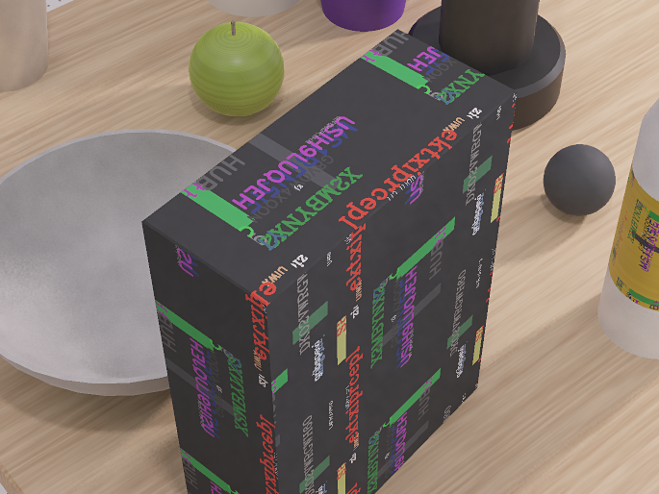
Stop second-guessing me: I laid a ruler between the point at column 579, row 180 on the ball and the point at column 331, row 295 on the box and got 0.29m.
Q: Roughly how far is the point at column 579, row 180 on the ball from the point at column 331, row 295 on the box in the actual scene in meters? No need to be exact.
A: 0.29m.
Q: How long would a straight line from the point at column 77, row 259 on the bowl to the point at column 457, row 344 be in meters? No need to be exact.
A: 0.24m.
